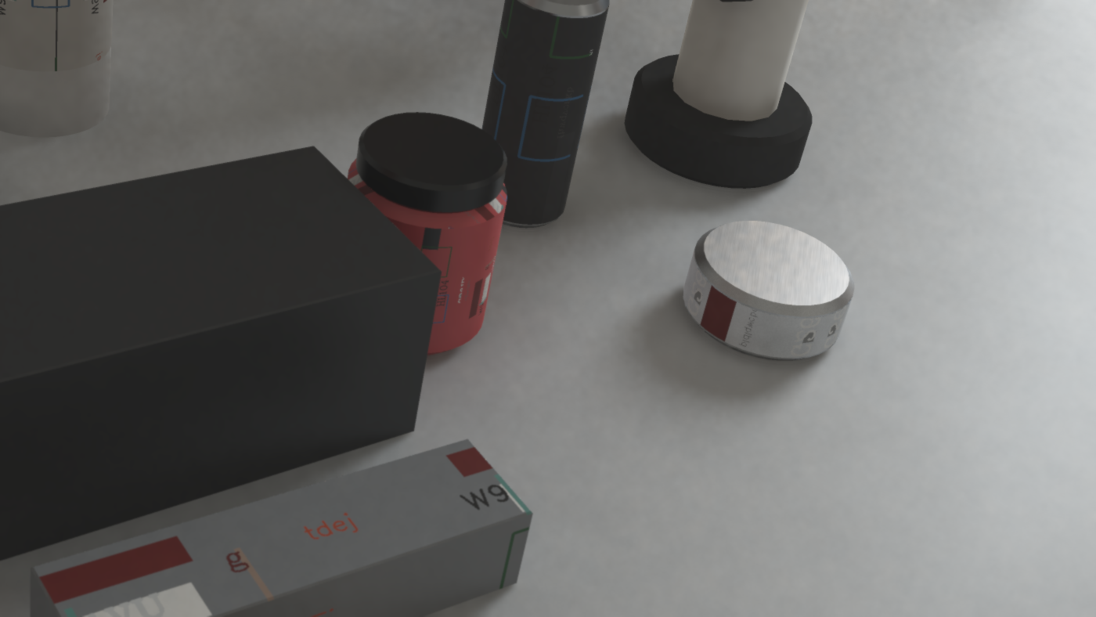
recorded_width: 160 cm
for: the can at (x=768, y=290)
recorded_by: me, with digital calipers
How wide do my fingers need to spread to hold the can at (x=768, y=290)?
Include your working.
160 cm can't be right, so I'll go by the picture.
Depth ≈ 85.0 cm
Edges: (689, 267), (846, 314)
Span in the image = √((846 − 689)² + (314 − 267)²) = 164 px
Focal length ≈ 1670 px
True span = depth × span in the image / focal length = 85.0 × 164 / 1670 = 8.3 cm
